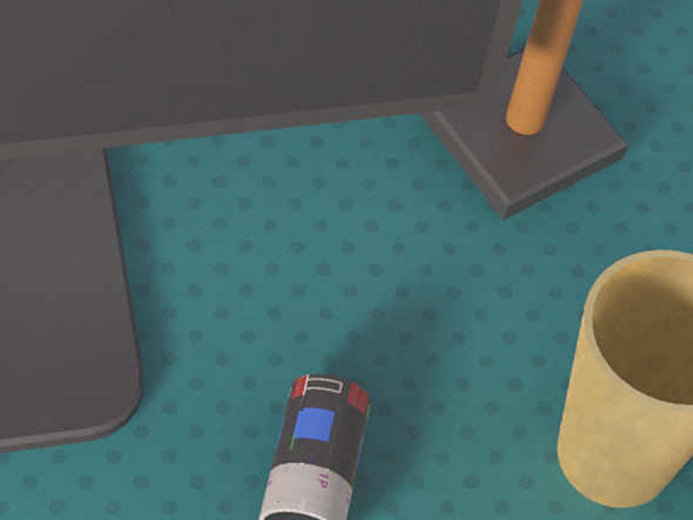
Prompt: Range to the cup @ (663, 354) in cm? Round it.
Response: 79

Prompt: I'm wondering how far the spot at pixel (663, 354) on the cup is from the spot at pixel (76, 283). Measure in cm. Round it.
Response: 24

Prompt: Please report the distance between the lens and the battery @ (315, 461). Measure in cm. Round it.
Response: 76

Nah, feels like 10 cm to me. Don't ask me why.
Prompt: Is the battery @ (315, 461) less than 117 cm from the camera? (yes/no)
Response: Yes

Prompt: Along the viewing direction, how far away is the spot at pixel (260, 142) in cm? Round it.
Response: 88

